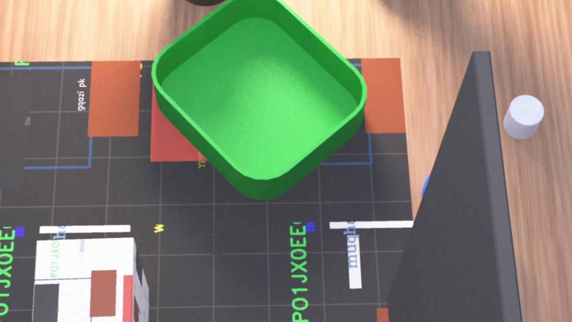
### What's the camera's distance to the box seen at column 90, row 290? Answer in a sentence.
The distance between the lens and the box seen at column 90, row 290 is 0.813 metres.

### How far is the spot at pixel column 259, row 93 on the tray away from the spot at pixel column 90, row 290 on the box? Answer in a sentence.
The 3D distance between the spot at pixel column 259, row 93 on the tray and the spot at pixel column 90, row 290 on the box comes to 0.297 metres.

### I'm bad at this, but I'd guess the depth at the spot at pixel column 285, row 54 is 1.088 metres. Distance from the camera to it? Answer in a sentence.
Measured from the camera, the spot at pixel column 285, row 54 is 1.05 metres away.

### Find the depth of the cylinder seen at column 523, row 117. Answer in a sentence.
The depth at the cylinder seen at column 523, row 117 is 0.996 metres.

